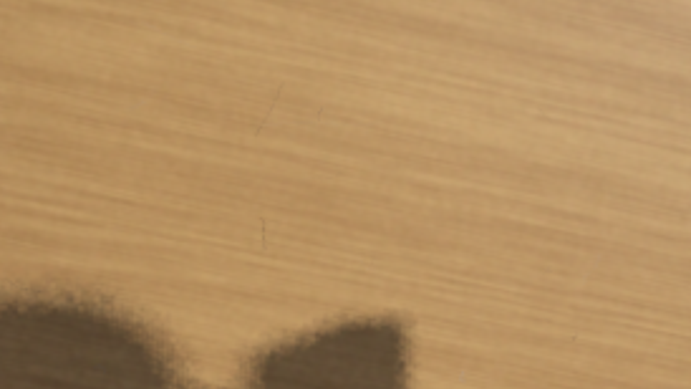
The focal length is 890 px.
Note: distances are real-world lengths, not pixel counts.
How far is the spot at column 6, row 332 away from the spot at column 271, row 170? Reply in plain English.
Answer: About 2 in, straight-line.
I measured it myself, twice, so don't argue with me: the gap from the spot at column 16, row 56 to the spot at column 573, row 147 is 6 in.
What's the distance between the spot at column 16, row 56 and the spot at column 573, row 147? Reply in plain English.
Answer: It comes to 6 in.
